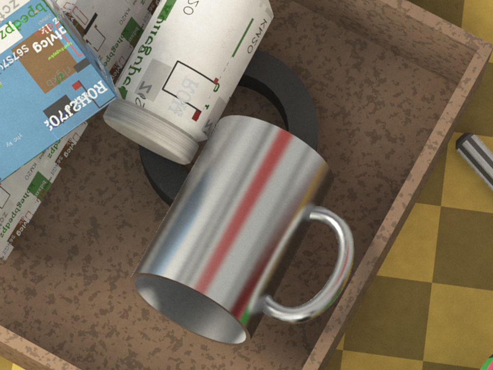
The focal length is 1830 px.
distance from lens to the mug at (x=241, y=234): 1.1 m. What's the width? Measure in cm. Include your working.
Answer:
Distance ≈ 110.0 cm (as stated)
Endpoints: (176, 196), (341, 290)
Size in the image = √((341 − 176)² + (290 − 196)²) = 190 px
Real size = distance × size in the image / focal length = 110.0 × 190 / 1830 = 11.4 cm
